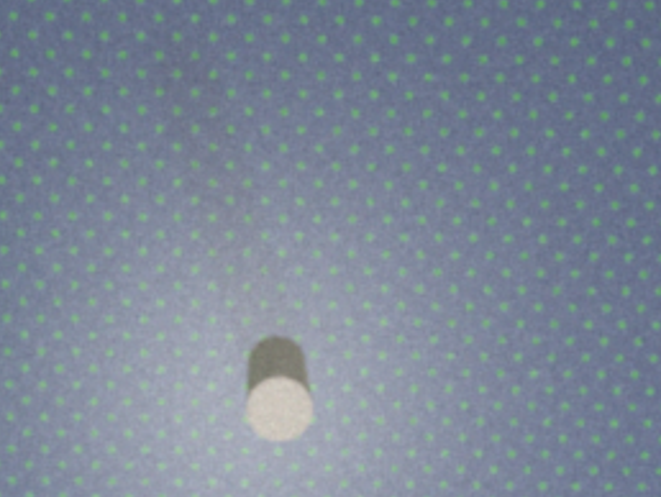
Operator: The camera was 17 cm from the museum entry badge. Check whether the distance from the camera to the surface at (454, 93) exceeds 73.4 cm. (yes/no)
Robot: no
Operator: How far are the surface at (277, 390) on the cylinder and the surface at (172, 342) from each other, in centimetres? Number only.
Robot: 7.1
